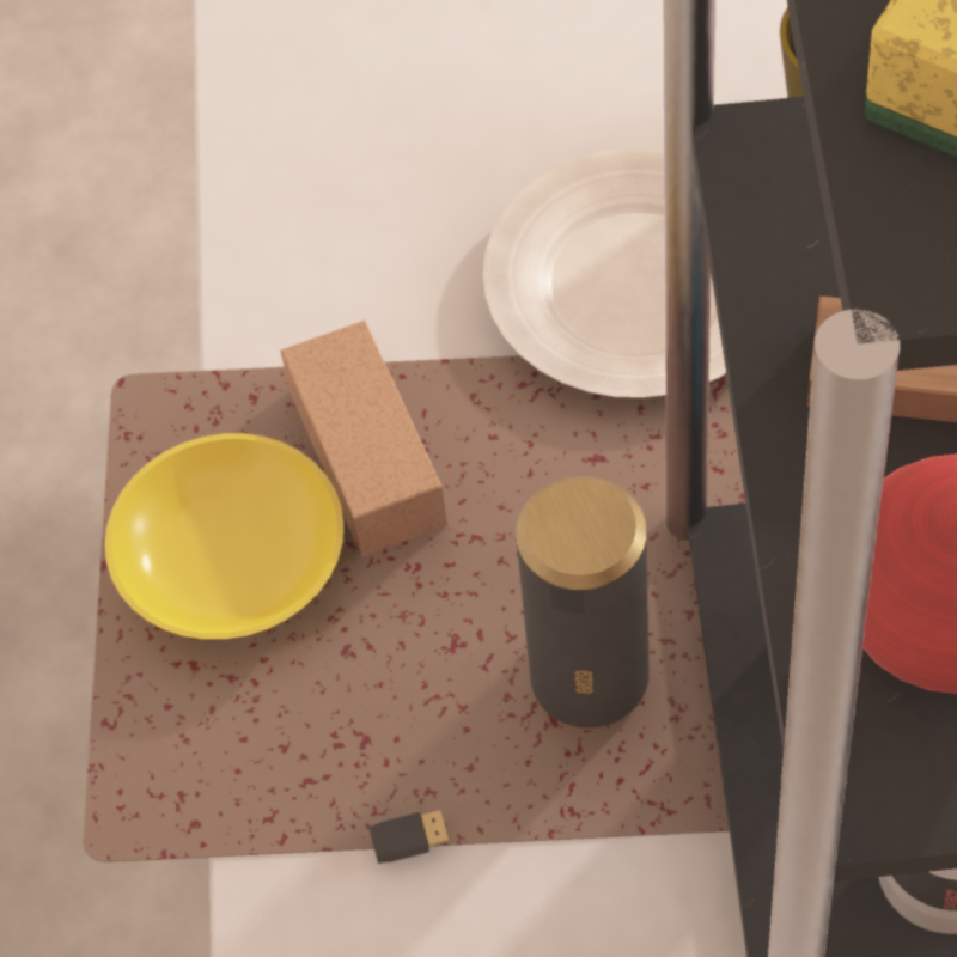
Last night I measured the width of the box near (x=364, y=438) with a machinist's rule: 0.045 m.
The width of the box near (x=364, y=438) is 0.045 m.
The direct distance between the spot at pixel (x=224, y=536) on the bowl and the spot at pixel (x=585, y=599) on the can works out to 0.227 m.
